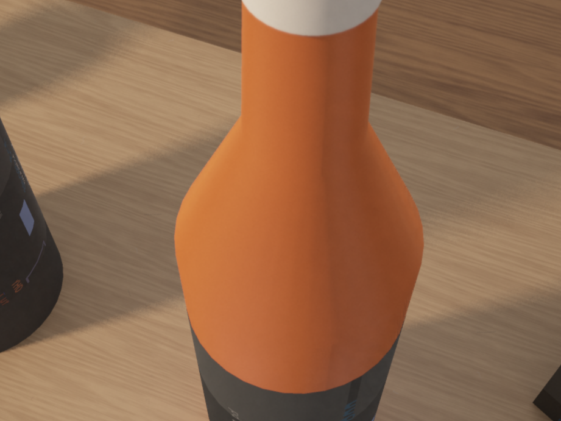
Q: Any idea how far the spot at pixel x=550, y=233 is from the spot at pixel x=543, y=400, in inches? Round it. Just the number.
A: 4
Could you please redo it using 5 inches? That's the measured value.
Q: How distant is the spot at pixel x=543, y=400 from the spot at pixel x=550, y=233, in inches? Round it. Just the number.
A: 5
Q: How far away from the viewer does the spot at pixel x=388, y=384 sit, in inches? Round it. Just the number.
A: 20
